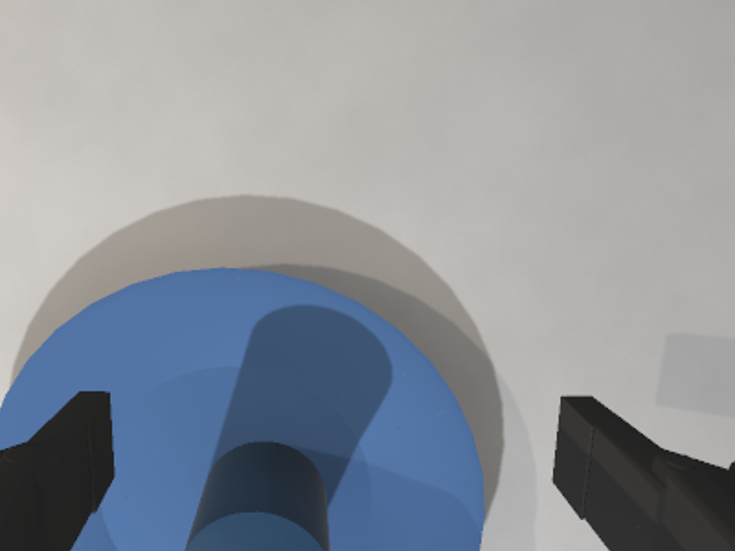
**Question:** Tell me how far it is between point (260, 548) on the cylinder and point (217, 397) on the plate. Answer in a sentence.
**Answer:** The vector from point (260, 548) on the cylinder to point (217, 397) on the plate has a length of 6.7 centimeters.

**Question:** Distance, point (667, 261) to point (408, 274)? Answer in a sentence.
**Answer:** Between point (667, 261) and point (408, 274), the distance is 10.7 centimeters.

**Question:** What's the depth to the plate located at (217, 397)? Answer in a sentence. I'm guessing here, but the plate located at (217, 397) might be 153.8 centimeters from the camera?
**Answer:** In camera coordinates, the plate located at (217, 397) has a depth of 25.6 centimeters.

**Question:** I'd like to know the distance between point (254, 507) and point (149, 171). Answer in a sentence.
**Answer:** A straight line from point (254, 507) to point (149, 171) would be 13.8 centimeters long.

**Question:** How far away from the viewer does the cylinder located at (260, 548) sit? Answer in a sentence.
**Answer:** In camera coordinates, the cylinder located at (260, 548) has a depth of 21.4 centimeters.

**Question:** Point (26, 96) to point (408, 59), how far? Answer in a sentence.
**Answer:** Between point (26, 96) and point (408, 59), the distance is 15.5 centimeters.

